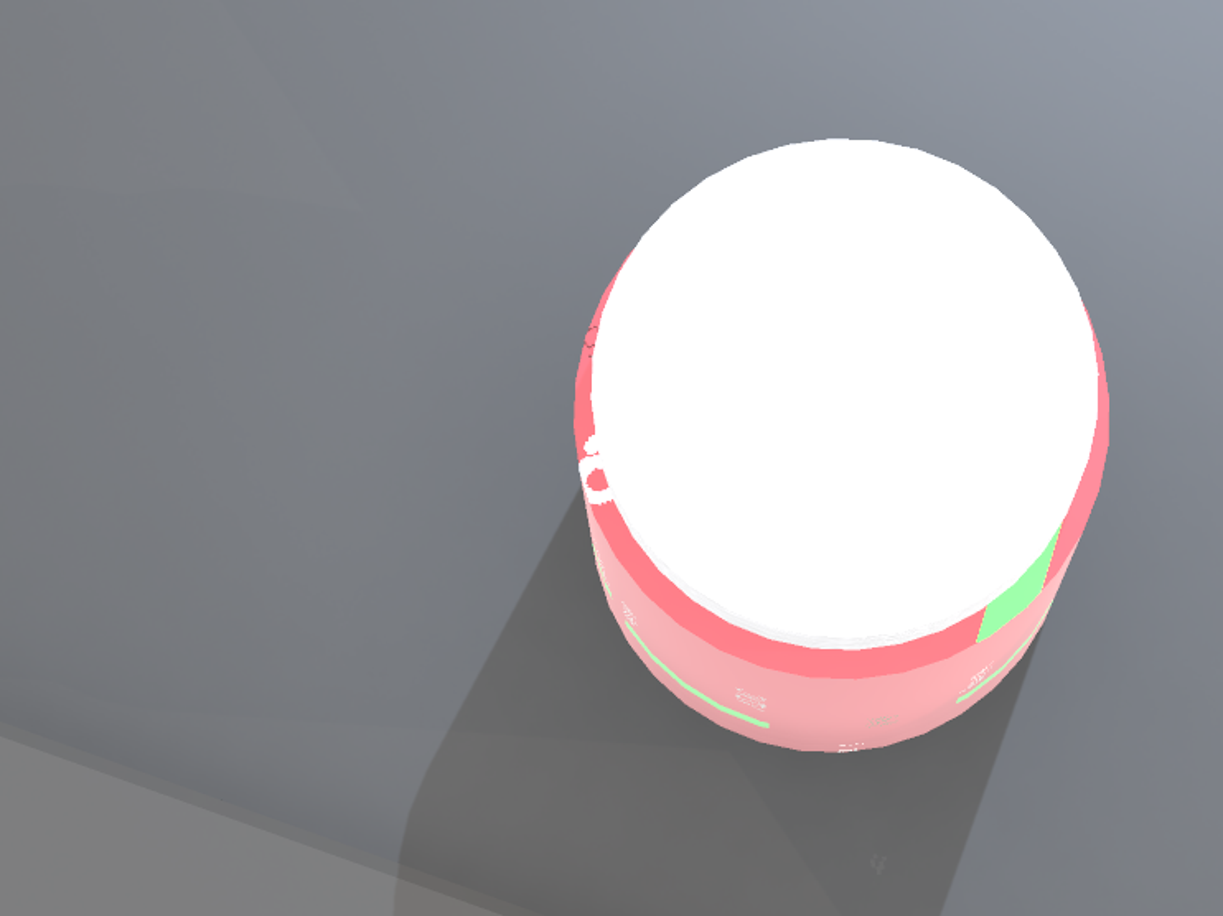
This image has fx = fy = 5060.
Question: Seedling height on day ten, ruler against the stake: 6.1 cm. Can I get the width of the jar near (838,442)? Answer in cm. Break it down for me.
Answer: Depth ≈ 61.3 cm
Edge pixels: (585, 337), (1076, 547)
Size in pixels = √((1076 − 585)² + (547 − 337)²) = 534 px
Physical size = depth × size in pixels ÷ focal length = 61.3 × 534 ÷ 5060 = 6.5 cm
